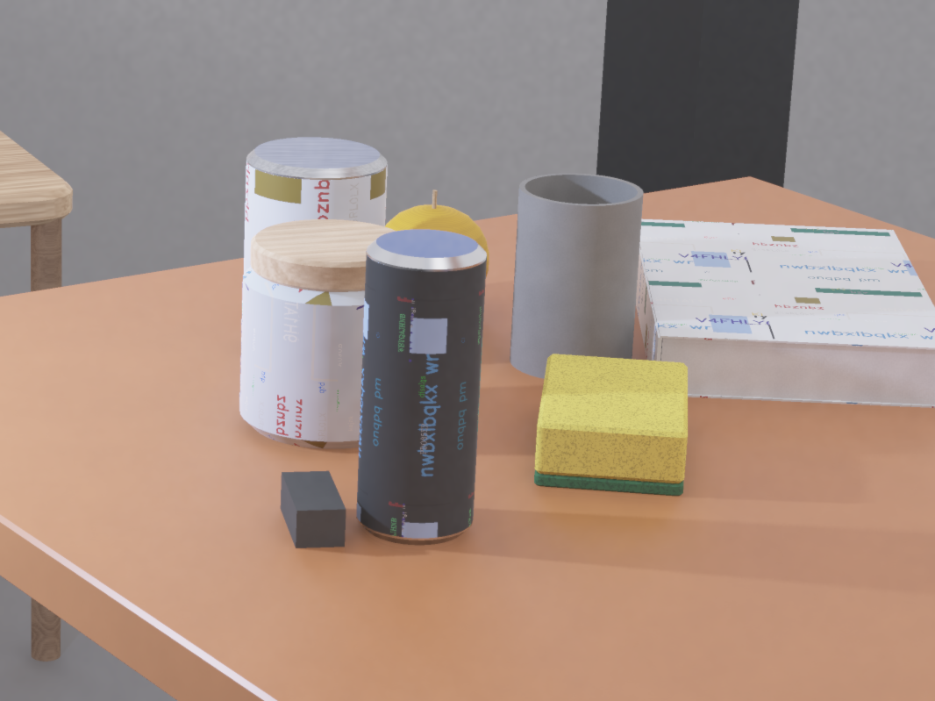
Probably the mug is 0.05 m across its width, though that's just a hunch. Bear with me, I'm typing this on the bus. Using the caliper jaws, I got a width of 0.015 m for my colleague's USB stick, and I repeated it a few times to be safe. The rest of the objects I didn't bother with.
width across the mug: 0.06 m
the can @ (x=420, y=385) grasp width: 0.05 m
